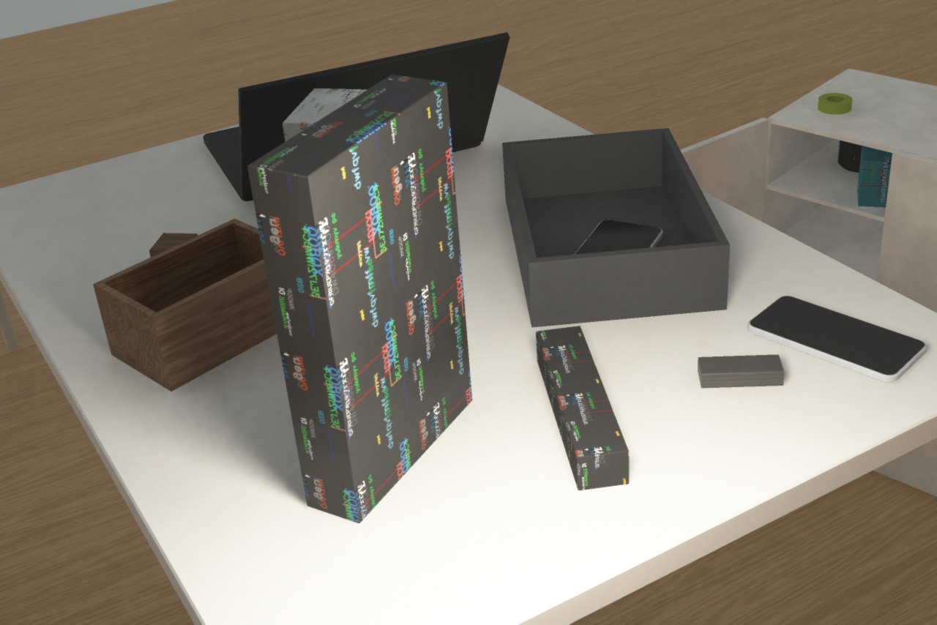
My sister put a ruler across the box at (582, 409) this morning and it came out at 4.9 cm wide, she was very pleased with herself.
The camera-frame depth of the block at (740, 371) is 112.6 cm.
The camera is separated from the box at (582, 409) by 105.9 cm.
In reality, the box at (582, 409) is 4.9 cm wide.
